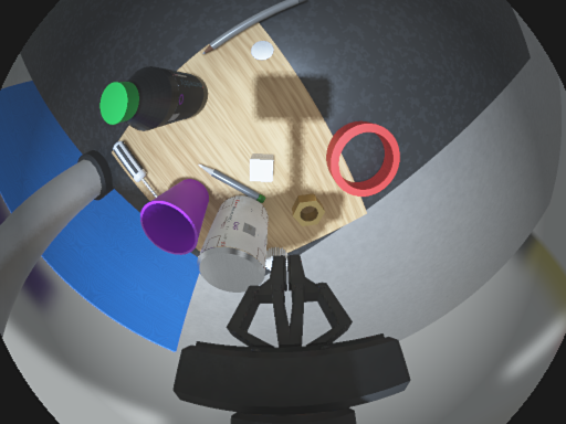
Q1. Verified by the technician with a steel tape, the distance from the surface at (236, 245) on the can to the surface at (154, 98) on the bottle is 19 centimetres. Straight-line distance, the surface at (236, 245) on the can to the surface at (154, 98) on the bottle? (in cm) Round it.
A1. 19 centimetres

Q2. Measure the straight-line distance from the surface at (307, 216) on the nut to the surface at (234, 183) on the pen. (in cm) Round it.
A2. 15 centimetres

